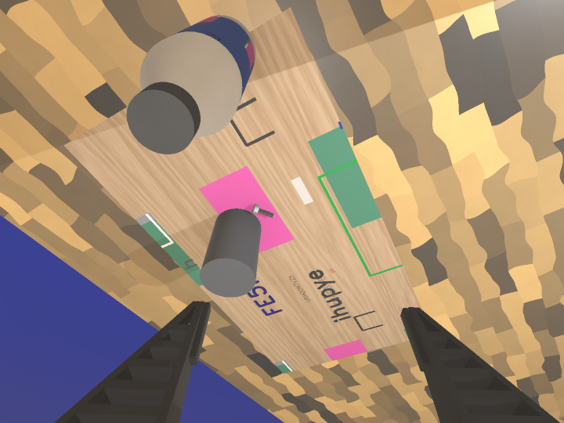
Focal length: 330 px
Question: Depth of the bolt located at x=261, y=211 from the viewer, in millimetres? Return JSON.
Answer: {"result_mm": 382}

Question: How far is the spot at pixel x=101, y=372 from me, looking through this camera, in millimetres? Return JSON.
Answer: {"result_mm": 2356}

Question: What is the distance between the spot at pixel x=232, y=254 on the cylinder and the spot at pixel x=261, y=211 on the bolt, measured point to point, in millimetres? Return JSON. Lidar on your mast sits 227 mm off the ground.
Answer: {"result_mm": 75}

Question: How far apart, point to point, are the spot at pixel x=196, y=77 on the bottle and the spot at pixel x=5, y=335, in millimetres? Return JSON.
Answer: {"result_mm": 2748}

